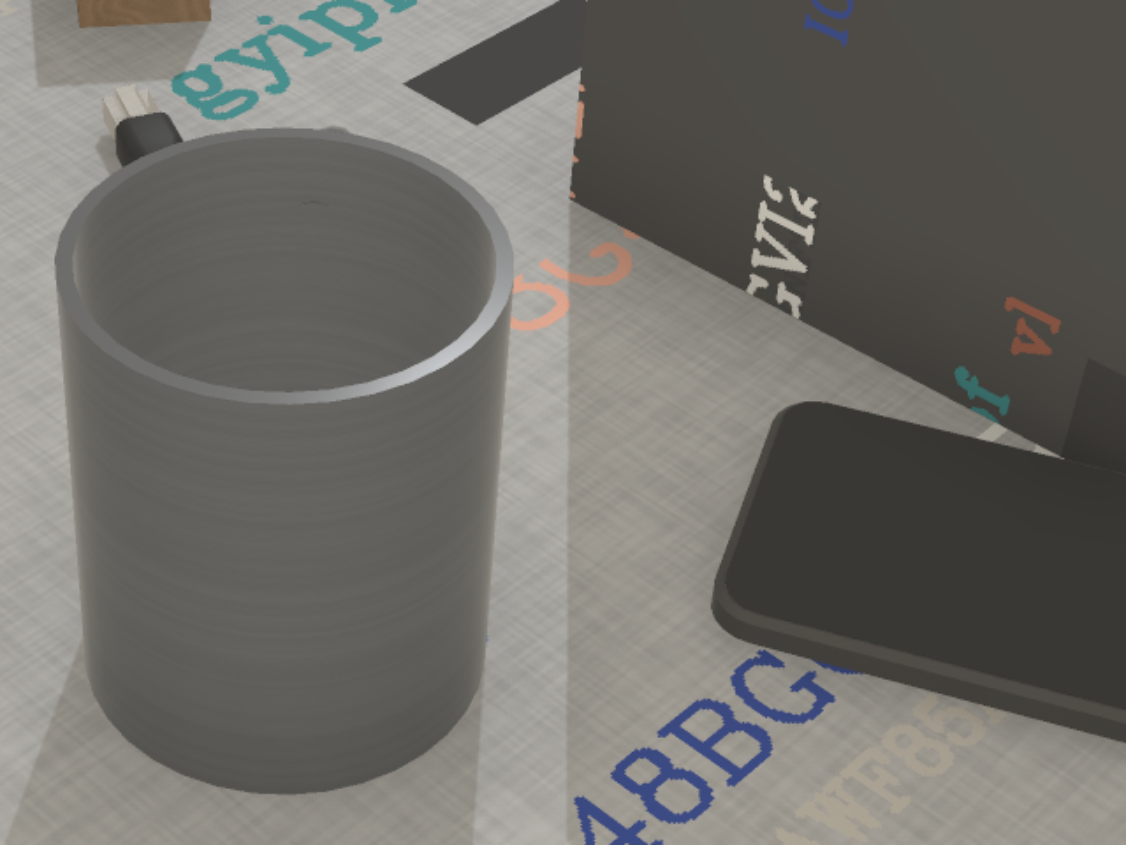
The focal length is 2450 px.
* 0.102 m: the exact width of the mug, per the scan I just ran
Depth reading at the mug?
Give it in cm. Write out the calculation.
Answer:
Real size = 10.2 cm (given)
Endpoints: (71, 476), (499, 445)
Size in the image = sqrt((499 - 71)^2 + (476 - 445)^2) = 429 px
Depth = focal length * real size / size in the image = 2450 * 10.2 / 429 = 58.3 cm
